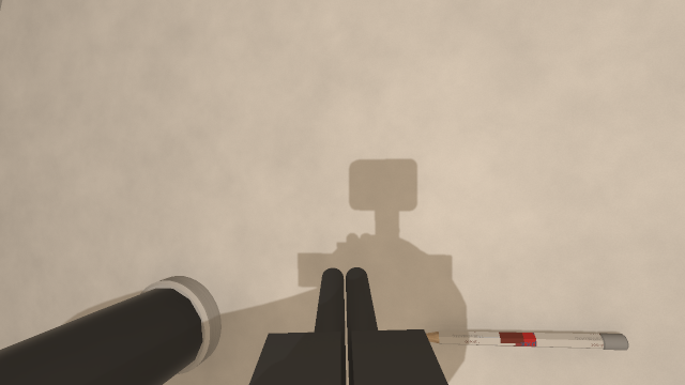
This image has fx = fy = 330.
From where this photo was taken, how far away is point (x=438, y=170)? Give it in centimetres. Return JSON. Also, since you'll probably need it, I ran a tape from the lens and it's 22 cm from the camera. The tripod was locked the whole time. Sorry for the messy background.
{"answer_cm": 22}
